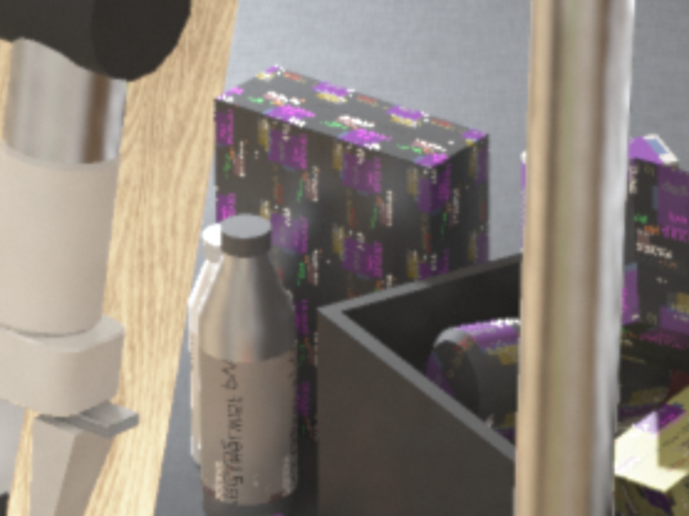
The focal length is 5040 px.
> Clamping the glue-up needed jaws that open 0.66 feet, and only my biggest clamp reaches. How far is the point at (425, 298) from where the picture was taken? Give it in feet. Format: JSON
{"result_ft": 9.5}
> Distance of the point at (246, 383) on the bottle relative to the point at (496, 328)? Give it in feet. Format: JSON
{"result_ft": 0.6}
